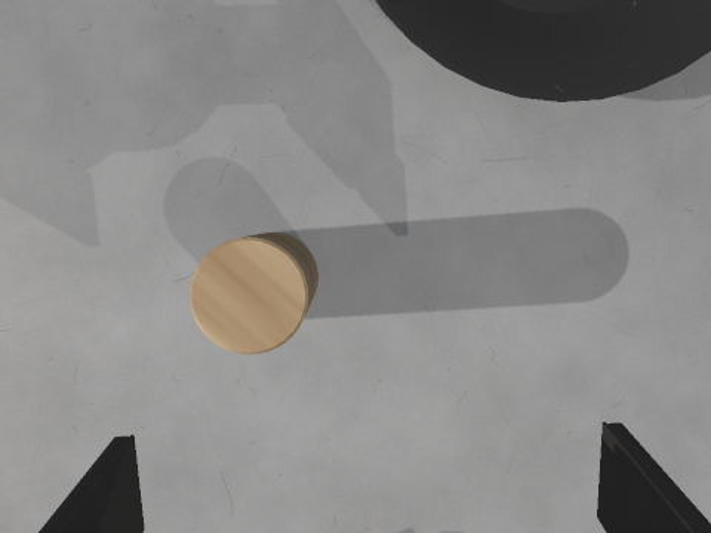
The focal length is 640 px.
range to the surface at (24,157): 24.5 cm
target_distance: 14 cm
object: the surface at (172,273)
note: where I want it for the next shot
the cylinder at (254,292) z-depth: 18.7 cm
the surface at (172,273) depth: 24.9 cm
